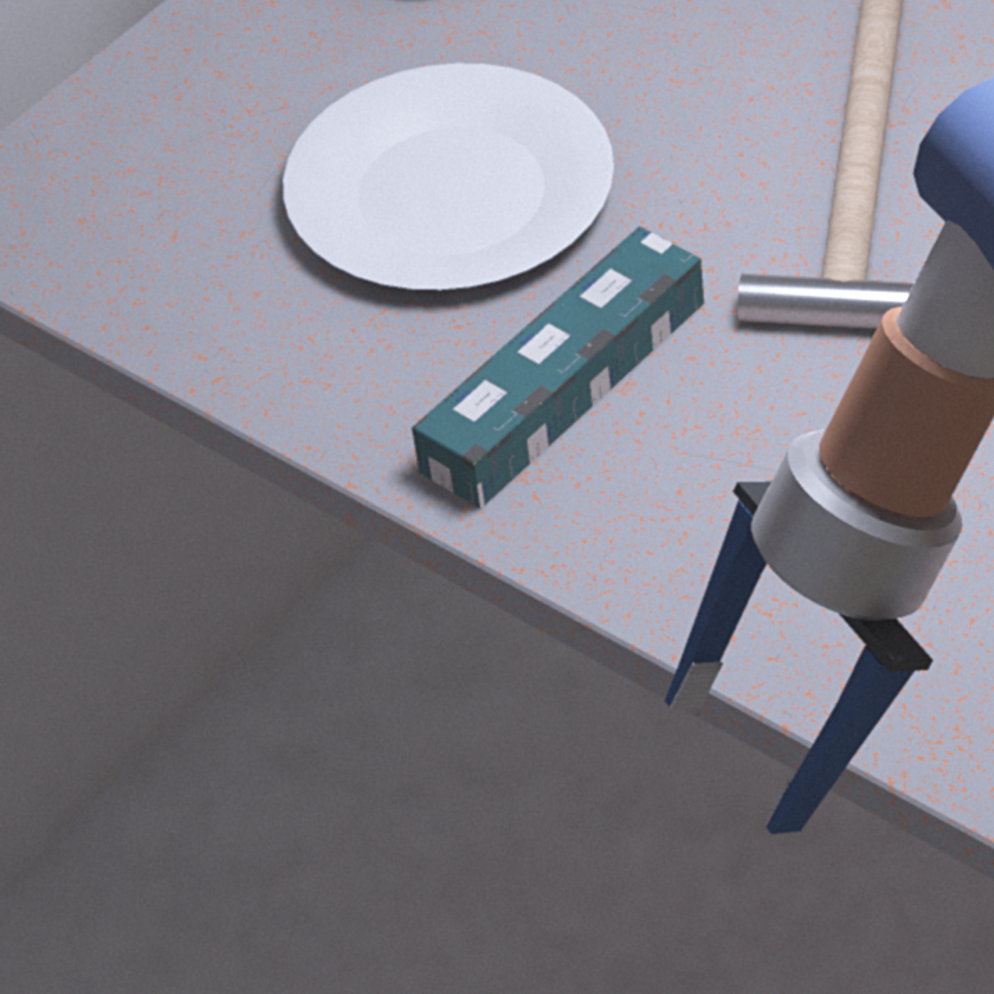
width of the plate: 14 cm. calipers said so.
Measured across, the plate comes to 14 cm.
